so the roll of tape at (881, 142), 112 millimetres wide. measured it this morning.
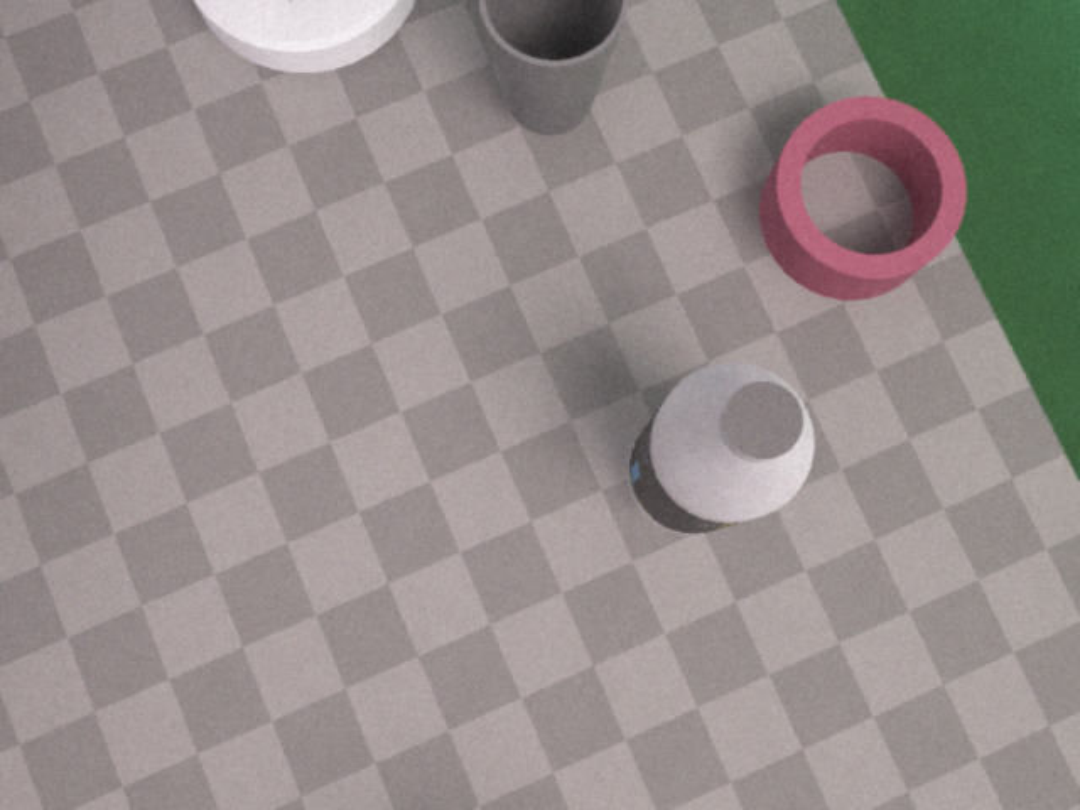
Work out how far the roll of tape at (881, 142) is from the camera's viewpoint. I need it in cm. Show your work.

True size ~ 11.2 cm (your figure)
Endpoints: (777, 263), (943, 130)
Size in pixels = sqrt((943 - 777)**2 + (263 - 130)**2) = 213 px
Focal length ~ 1160 px
Depth = focal length * true size / size in pixels = 1160 * 11.2 / 213 = 61.0 cm
